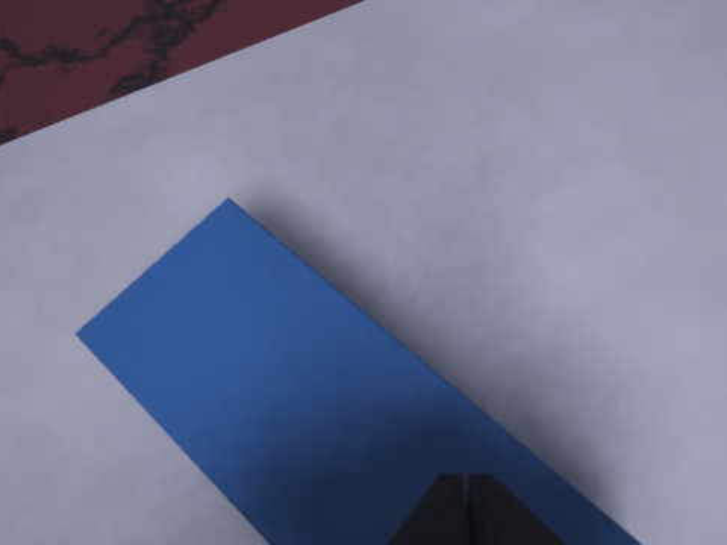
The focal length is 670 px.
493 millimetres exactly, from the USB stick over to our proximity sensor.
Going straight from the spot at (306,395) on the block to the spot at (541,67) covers 191 millimetres.
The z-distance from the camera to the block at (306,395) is 185 millimetres.
